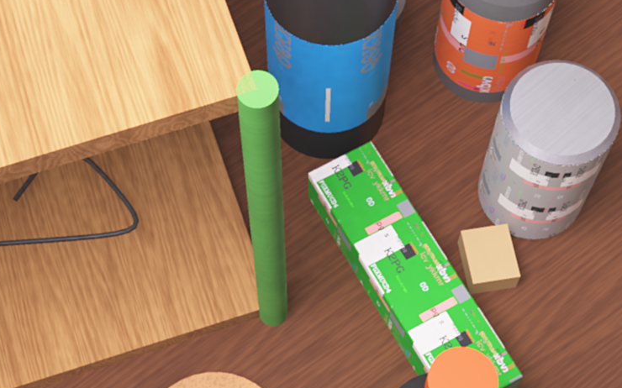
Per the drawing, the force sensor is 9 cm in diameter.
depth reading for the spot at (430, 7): 91.9 cm
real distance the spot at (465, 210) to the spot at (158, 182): 19.7 cm
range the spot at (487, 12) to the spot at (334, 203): 14.7 cm
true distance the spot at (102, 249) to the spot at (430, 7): 28.1 cm
